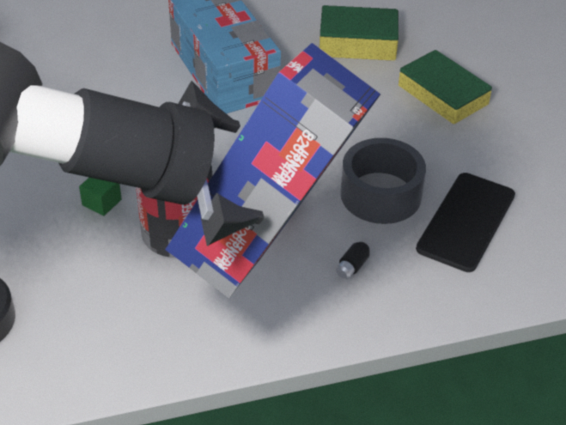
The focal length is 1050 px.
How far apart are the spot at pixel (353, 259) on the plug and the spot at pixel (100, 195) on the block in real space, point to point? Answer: 0.299 m
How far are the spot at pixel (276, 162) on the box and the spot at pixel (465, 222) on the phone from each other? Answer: 0.445 m
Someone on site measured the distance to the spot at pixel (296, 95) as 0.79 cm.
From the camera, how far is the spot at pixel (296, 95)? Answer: 0.79 cm can't be right. It looks like about 0.793 m.
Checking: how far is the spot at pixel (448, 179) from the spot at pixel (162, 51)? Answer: 0.444 m
